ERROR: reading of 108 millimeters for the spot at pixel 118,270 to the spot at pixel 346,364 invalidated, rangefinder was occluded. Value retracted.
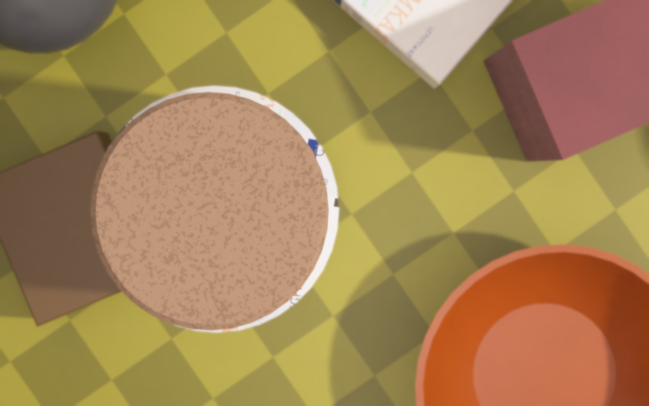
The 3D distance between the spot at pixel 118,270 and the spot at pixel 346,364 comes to 158 millimeters.
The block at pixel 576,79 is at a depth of 396 millimeters.
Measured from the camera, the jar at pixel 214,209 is 338 millimeters away.
